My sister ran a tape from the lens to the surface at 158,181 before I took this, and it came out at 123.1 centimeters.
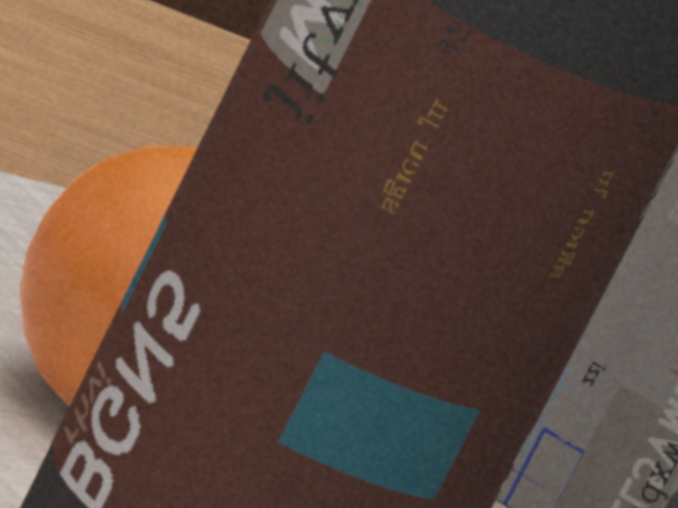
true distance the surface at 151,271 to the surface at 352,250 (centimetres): 5.3
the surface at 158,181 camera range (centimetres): 123.1
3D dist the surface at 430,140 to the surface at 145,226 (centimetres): 21.5
